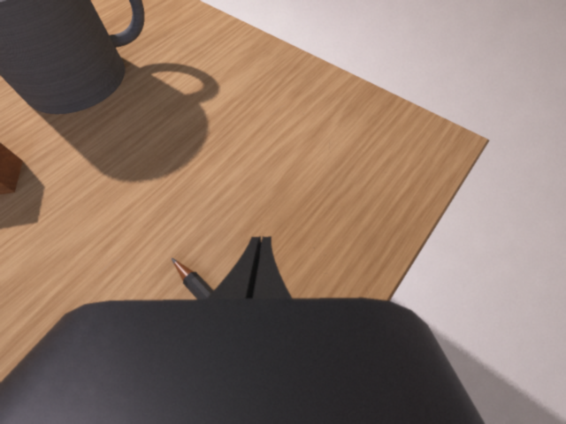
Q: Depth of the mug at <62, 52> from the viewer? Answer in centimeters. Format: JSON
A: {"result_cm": 22}
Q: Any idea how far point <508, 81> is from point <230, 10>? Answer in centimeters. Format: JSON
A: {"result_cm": 128}
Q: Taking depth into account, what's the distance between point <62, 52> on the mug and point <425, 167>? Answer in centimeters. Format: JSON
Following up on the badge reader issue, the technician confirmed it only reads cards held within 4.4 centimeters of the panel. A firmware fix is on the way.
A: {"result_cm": 28}
